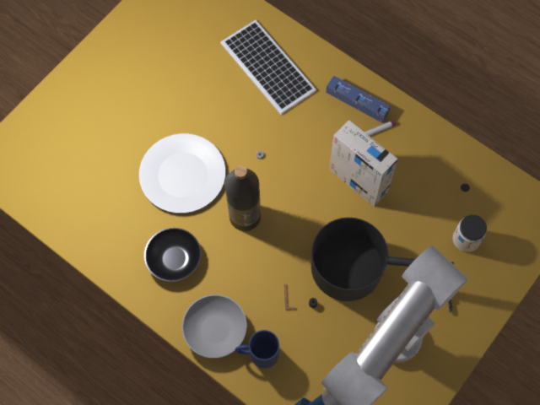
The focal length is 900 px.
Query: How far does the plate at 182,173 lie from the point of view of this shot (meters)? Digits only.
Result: 2.54
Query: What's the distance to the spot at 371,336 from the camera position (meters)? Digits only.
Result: 1.9
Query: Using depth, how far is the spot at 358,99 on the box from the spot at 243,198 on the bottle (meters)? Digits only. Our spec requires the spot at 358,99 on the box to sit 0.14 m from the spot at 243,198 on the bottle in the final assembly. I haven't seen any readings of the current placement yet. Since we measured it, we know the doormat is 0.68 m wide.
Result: 0.54
